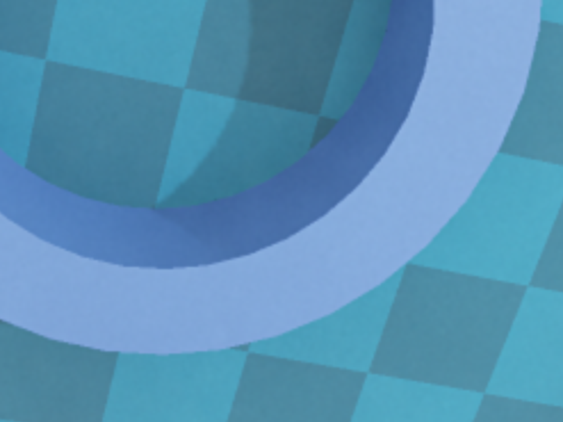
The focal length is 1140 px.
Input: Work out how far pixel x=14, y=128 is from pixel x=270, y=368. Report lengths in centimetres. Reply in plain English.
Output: Close to 6.7 cm.
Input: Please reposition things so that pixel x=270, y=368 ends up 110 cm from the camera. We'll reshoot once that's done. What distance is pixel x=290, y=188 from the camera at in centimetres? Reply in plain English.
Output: Around 19.2 cm.
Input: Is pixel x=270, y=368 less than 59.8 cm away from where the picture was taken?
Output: Yep.
